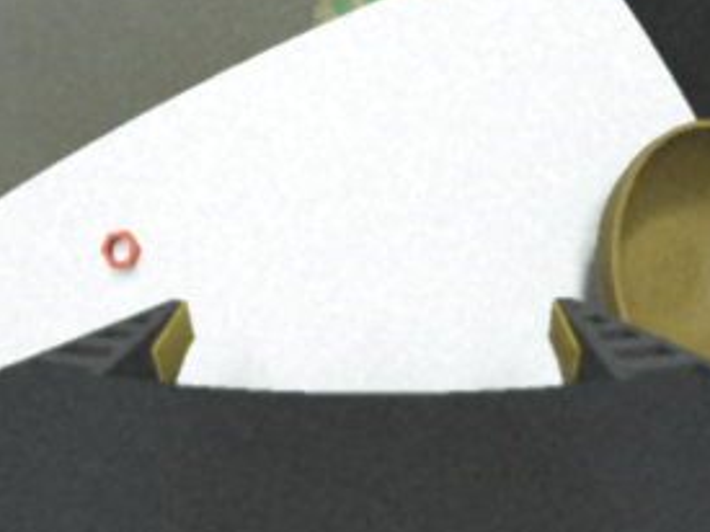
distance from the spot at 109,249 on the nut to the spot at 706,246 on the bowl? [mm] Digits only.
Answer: 305
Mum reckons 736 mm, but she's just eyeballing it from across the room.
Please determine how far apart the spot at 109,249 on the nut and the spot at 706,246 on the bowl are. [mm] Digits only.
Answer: 305
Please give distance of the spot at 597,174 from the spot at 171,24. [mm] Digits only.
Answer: 665
